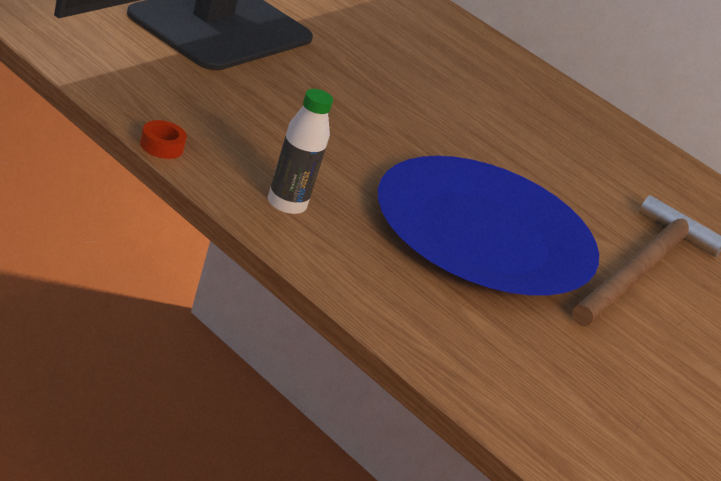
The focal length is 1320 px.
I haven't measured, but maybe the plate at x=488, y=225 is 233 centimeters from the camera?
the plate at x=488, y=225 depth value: 155 centimeters.
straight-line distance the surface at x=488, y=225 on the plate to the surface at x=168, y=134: 38 centimeters.
